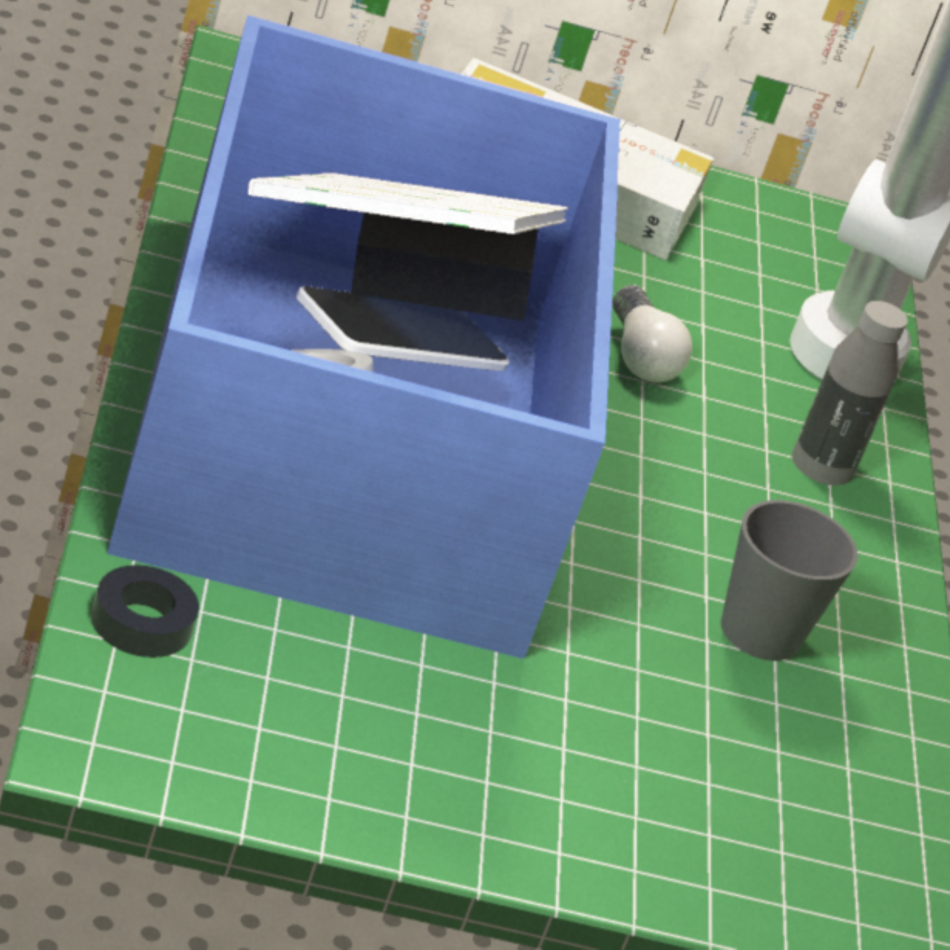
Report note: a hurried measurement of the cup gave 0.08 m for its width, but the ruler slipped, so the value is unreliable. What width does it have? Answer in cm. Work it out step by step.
Distance from the camera ~ 205.5 cm
Edges: (735, 550), (825, 610)
Size in pixels = sqrt((825 - 735)**2 + (610 - 550)**2) = 108 px
Focal length ~ 3290 px
Physical size = distance from the camera * size in pixels / focal length = 205.5 * 108 / 3290 = 6.7 cm
